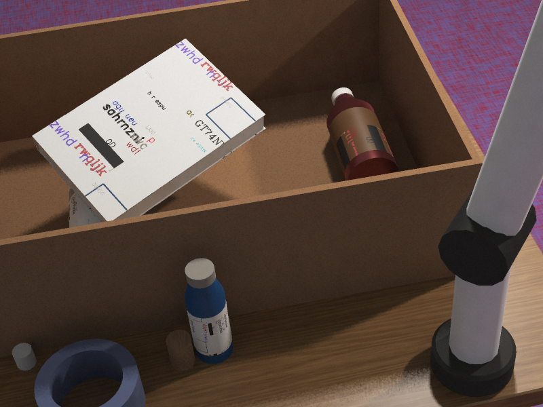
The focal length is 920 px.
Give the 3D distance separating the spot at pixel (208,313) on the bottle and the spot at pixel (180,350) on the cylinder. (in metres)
0.062

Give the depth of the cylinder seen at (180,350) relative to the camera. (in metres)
0.983

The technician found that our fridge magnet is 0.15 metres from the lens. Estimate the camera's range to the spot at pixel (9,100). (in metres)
1.276

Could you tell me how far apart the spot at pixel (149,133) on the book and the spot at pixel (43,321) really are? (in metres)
0.26

